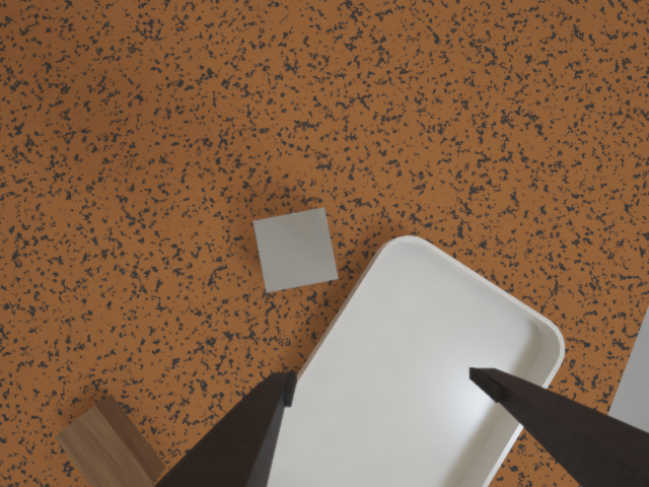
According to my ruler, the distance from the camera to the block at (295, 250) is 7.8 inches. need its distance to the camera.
7.8 inches
